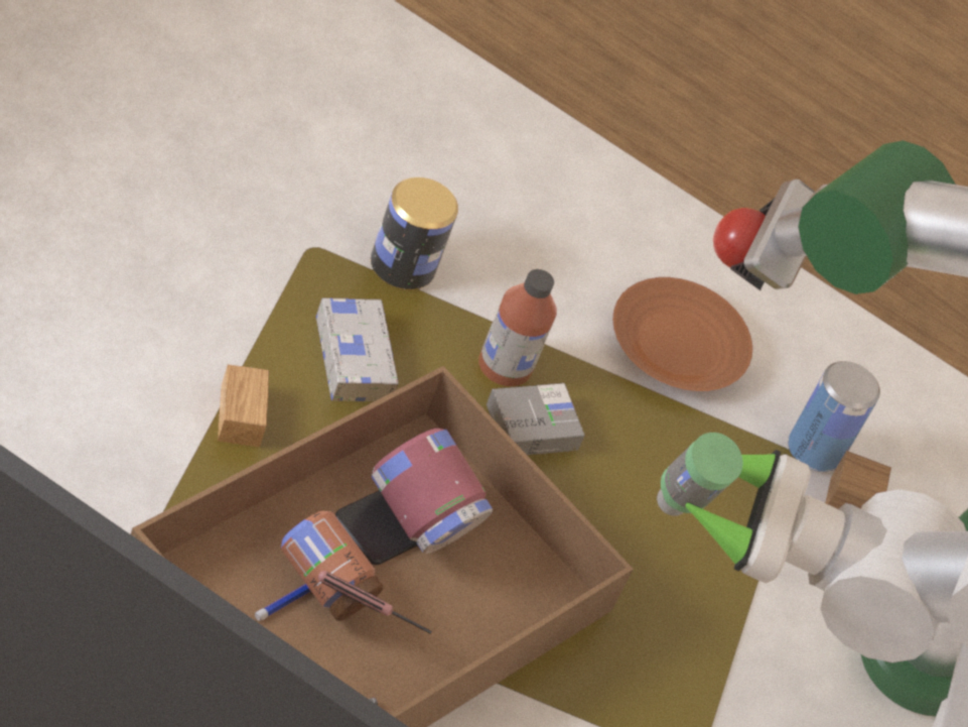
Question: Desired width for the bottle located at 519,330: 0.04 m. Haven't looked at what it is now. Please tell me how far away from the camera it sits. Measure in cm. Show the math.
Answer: Physical size ≈ 5.9 cm
Endpoints: (496, 316), (547, 337)
Size in pixels = √((547 − 496)² + (337 − 316)²) = 55 px
Focal length ≈ 2690 px
Distance = focal length × physical size / size in pixels = 2690 × 5.9 / 55 = 288.6 cm
